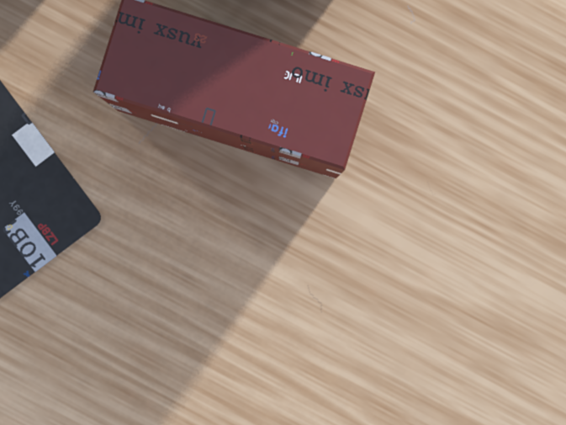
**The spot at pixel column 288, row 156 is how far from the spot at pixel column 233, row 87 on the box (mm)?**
33 millimetres

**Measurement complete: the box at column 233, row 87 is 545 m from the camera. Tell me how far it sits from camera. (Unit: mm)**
About 545 millimetres, going by the photo. Is 545 m a typo?

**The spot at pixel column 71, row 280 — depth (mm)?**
Looks like 631 millimetres.

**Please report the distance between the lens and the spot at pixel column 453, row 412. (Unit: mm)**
I'd estimate 631 millimetres.

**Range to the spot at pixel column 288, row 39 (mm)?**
Somewhere near 632 millimetres.

